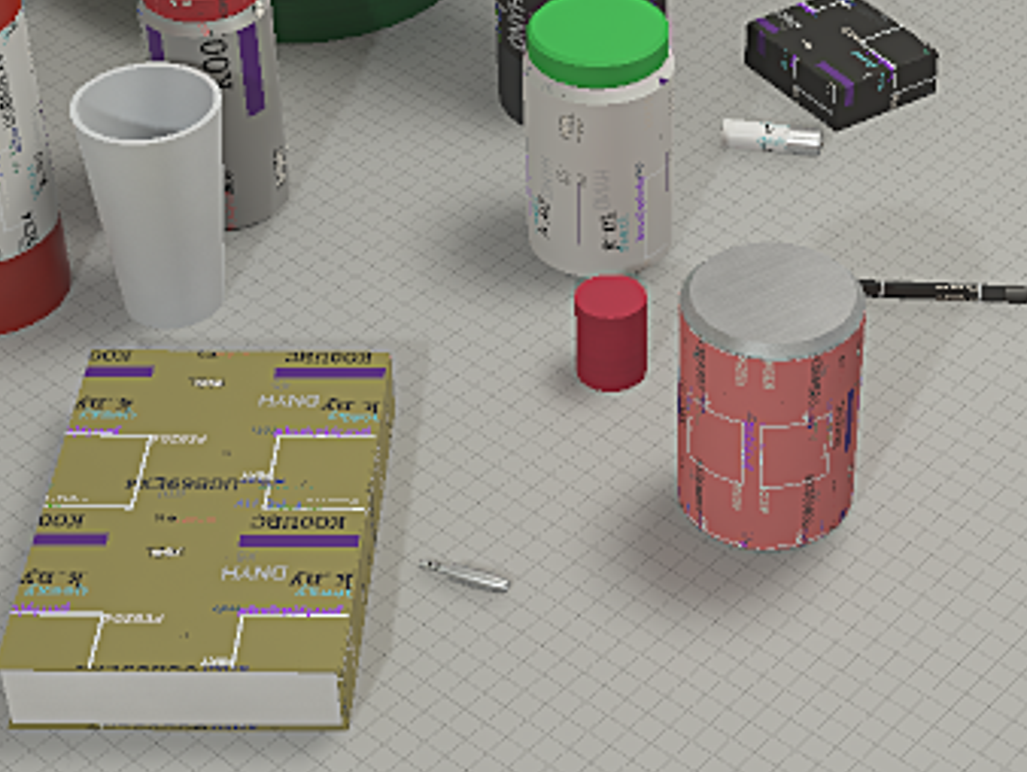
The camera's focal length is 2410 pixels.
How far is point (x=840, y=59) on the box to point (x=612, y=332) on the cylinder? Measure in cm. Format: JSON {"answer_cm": 26.1}
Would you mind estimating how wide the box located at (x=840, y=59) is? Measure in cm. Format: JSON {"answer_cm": 8.6}
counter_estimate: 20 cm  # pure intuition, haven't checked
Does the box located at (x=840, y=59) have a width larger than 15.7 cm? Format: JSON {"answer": false}
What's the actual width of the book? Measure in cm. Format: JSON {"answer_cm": 13.3}
